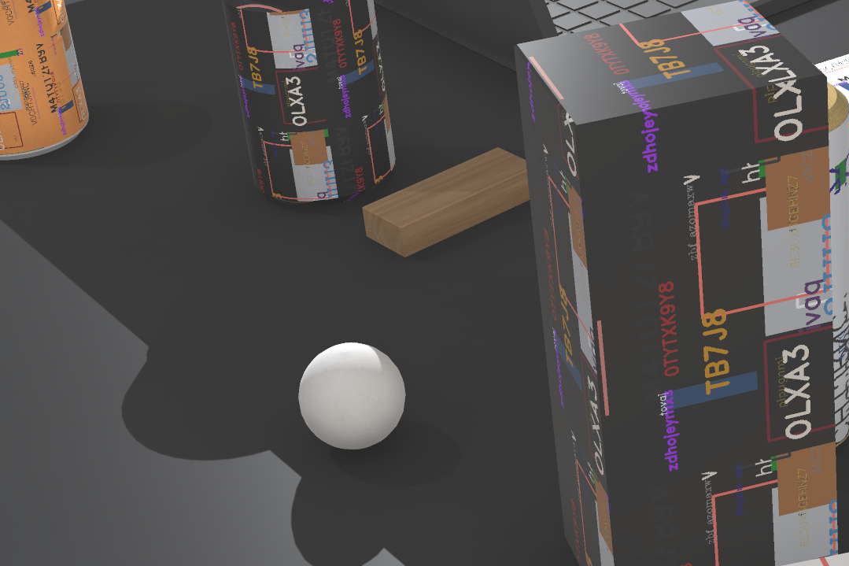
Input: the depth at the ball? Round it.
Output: 29 inches
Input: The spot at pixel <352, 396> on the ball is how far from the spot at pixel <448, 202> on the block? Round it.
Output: 7 inches
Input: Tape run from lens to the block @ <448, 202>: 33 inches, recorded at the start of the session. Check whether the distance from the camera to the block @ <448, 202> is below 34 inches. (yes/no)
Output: yes
